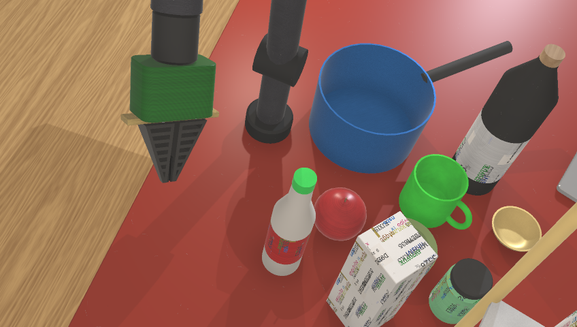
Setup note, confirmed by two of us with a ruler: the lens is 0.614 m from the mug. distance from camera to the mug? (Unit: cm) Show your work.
Distance from the camera ≈ 61.4 cm (as stated)
No estimate is needed, so the answer is 61.4 cm.
